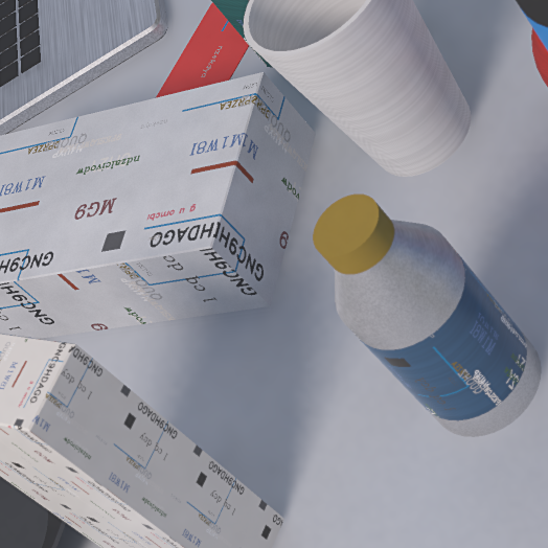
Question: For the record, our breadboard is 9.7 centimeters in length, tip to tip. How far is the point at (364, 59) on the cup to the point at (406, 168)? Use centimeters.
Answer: 8.6 centimeters

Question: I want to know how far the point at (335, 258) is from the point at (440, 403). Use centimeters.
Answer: 9.4 centimeters

